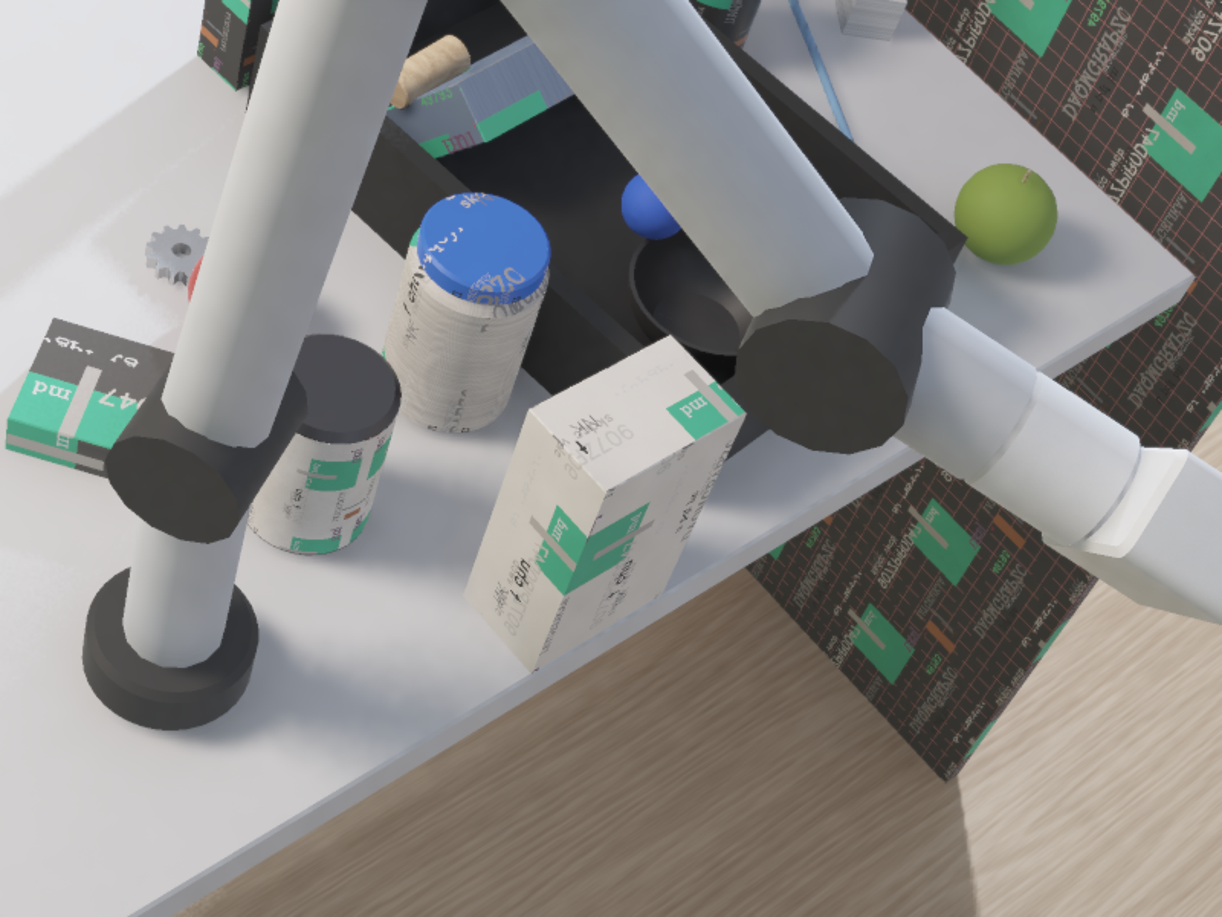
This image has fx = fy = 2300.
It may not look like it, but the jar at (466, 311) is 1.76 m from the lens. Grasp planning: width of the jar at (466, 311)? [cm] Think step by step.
Depth = 176.0 cm, as given
Opposite edges: (397, 290), (529, 334)
Size in pixels = √((529 - 397)² + (334 - 290)²) = 139 px
Physical size = depth × size in pixels / focal length = 176.0 × 139 / 2300 = 10.6 cm
